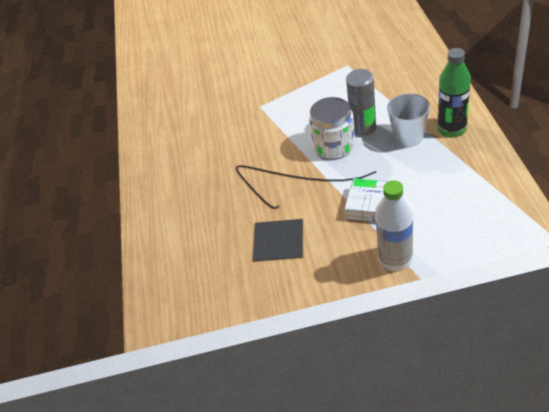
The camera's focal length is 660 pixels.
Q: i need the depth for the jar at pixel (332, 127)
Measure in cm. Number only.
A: 125.5
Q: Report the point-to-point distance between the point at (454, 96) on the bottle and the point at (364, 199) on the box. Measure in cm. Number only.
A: 26.2
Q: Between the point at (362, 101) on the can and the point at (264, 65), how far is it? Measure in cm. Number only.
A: 37
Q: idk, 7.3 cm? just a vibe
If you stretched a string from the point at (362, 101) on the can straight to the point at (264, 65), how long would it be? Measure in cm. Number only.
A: 37
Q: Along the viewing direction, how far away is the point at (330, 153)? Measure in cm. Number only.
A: 130
